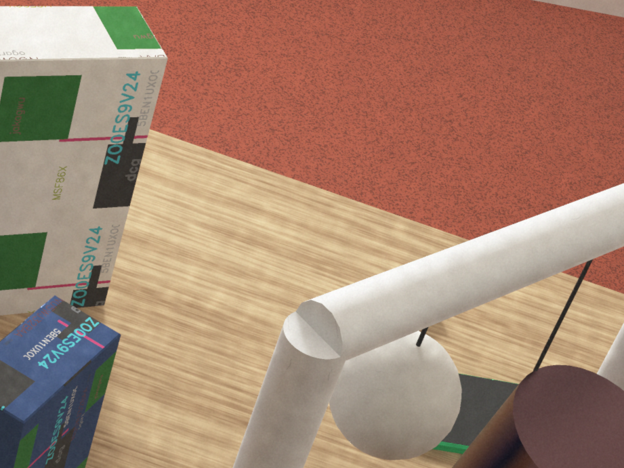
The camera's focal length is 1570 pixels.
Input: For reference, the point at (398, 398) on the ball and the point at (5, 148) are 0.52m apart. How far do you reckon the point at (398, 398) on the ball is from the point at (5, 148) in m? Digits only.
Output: 0.52
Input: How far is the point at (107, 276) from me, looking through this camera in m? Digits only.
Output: 1.387
